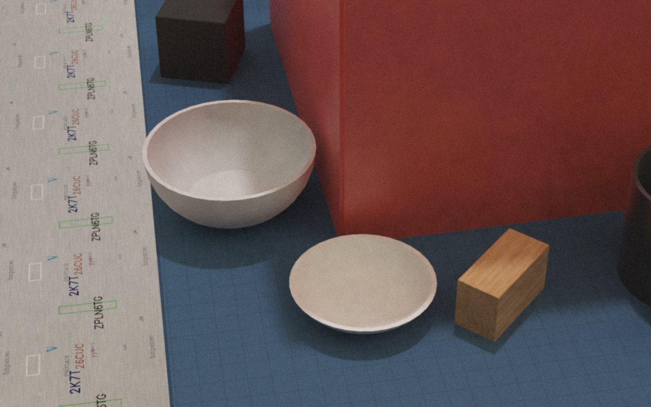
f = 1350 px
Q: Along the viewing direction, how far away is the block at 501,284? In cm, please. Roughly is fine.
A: Somewhere near 81 cm.
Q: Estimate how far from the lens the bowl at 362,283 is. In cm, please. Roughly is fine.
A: Close to 86 cm.
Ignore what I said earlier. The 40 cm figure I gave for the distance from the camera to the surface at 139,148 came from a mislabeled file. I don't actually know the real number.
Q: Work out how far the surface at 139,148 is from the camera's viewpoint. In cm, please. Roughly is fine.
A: 225 cm from the camera.
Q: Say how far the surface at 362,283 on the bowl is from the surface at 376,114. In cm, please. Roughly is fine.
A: roughly 11 cm
